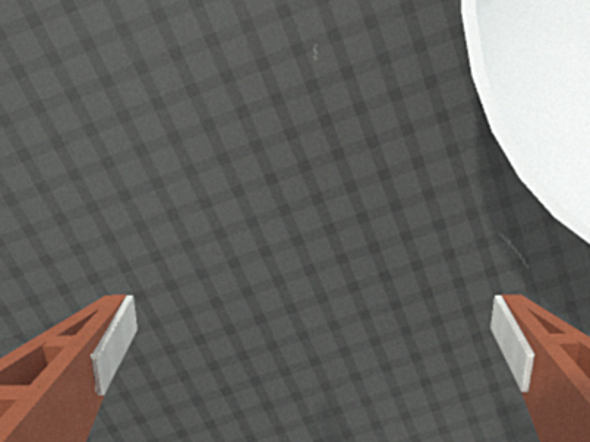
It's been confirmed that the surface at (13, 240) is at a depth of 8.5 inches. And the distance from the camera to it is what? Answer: 8.5 inches
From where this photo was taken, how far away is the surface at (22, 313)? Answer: roughly 8.9 inches
